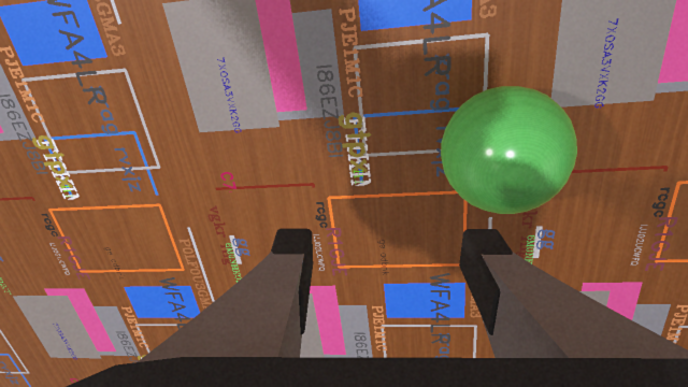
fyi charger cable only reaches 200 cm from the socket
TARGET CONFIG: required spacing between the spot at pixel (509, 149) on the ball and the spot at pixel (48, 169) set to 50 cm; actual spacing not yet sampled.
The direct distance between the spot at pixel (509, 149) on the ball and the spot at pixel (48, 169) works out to 26 cm.
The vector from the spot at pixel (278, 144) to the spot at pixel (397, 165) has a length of 7 cm.
